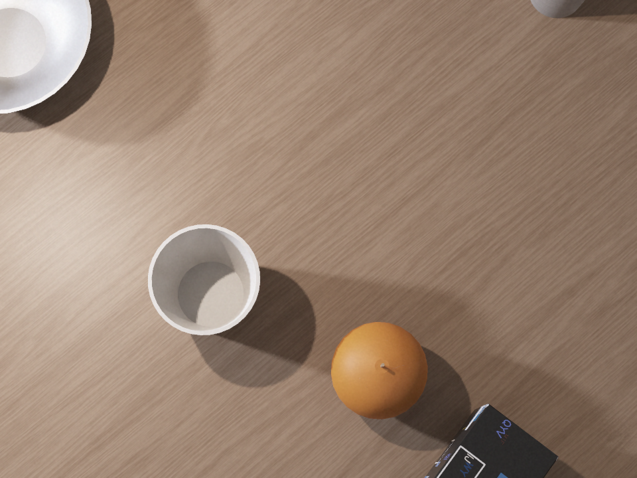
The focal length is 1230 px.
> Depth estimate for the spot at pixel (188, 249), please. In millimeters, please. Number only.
983
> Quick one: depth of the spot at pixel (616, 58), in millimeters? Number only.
1065
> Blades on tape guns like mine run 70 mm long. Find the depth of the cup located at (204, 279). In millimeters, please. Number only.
1017
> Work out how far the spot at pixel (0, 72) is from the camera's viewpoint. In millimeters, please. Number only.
1050
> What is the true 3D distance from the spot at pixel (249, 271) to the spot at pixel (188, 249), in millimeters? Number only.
54
